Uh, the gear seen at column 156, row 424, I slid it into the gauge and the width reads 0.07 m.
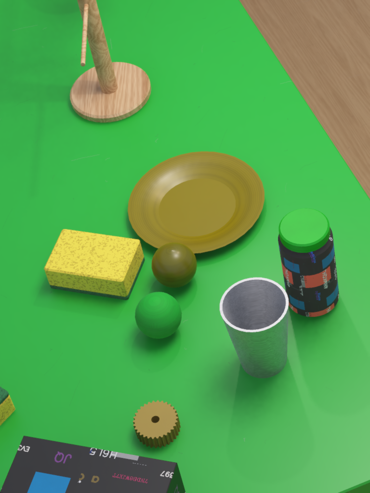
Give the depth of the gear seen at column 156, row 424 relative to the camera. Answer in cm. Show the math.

Actual size ≈ 7.0 cm (as stated)
Endpoints: (135, 430), (178, 417)
Size in pixels = sqrt((178 - 135)^2 + (430 - 417)^2) = 45 px
Focal length ≈ 1380 px
Depth = focal length * actual size / size in pixels = 1380 * 7.0 / 45 = 214.7 cm
